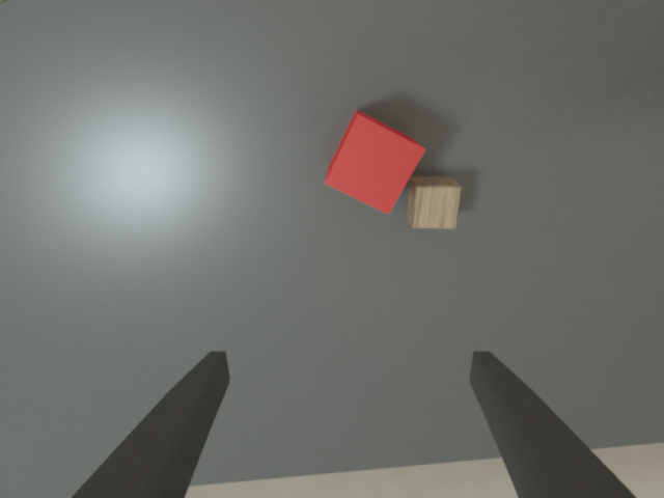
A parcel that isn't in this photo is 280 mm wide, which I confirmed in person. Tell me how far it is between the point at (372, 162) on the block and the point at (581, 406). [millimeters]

404 mm

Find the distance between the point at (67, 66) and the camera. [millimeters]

330 mm

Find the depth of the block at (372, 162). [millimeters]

296 mm

